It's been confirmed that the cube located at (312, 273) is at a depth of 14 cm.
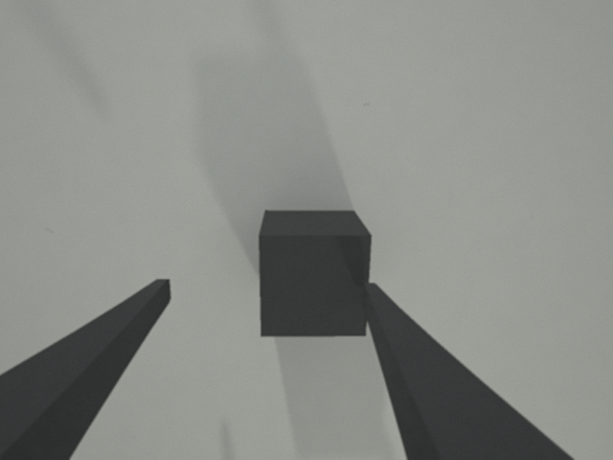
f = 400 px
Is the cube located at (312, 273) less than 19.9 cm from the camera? yes
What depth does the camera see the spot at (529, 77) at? 16.3 cm.
